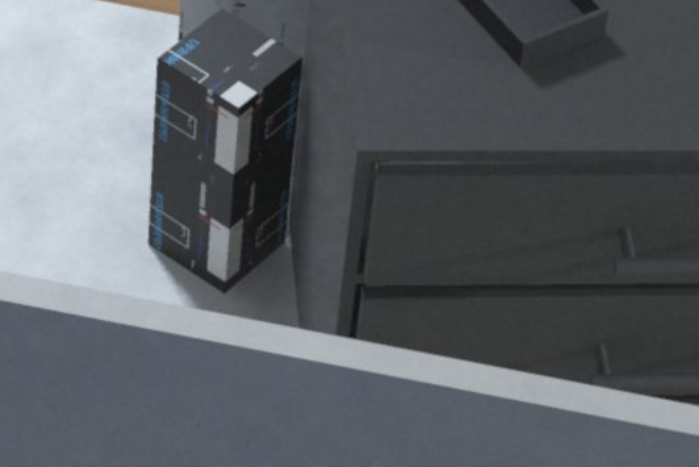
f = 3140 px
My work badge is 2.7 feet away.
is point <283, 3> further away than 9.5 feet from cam No.
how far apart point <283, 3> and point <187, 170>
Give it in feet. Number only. 0.5
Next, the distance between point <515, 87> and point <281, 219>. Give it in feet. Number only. 1.3
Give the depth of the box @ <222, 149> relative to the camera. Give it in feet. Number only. 7.3
